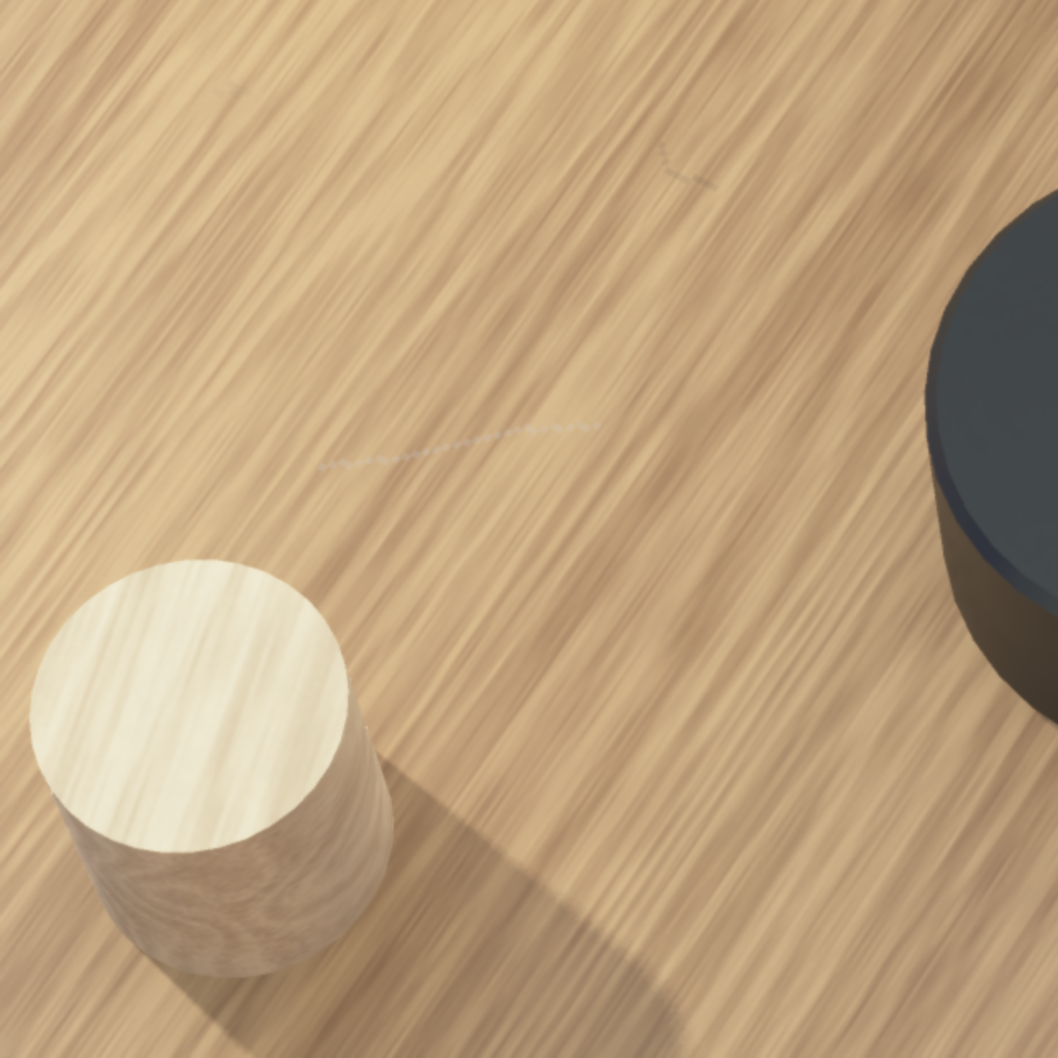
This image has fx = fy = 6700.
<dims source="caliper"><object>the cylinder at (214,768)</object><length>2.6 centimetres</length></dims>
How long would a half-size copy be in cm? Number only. 1.3
